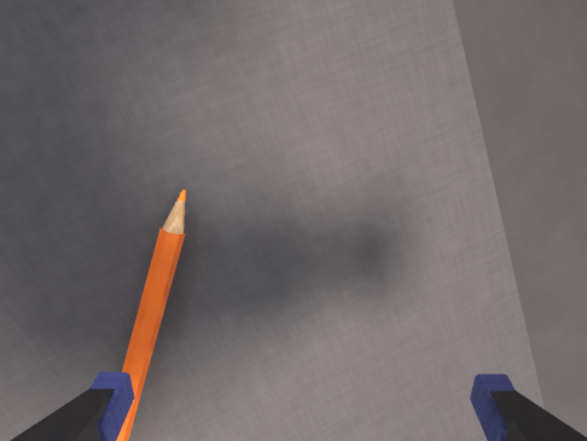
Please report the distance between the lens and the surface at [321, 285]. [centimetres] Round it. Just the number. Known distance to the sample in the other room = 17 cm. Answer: 17
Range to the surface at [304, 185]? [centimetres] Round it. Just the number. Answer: 16
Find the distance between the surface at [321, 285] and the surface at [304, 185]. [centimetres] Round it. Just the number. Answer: 4
